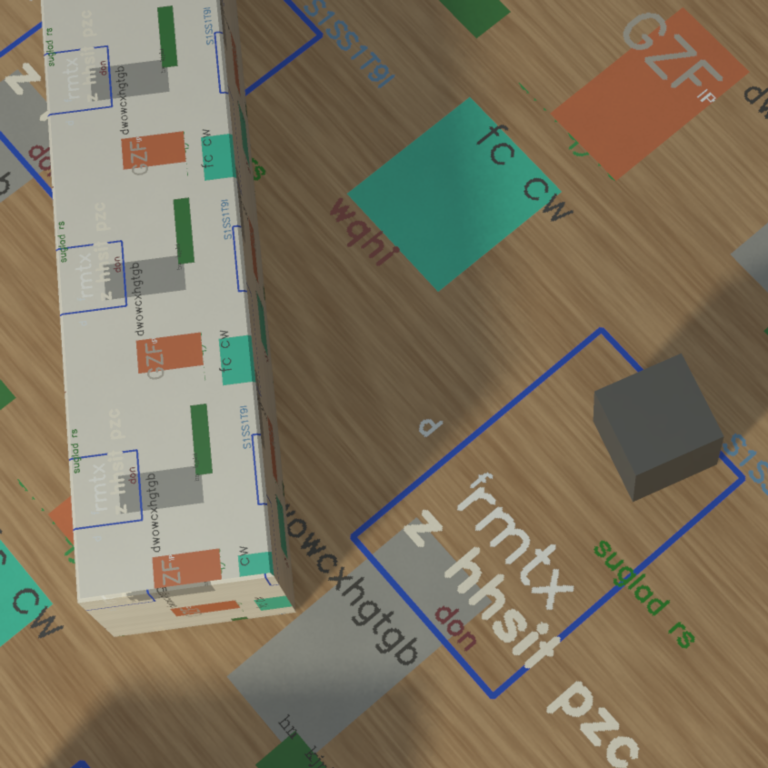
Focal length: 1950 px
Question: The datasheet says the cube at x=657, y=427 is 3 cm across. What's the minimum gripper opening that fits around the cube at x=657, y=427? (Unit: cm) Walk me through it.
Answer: Physical size ≈ 3.0 cm (your figure)
There's nothing to calculate: the width is 3.0 cm.
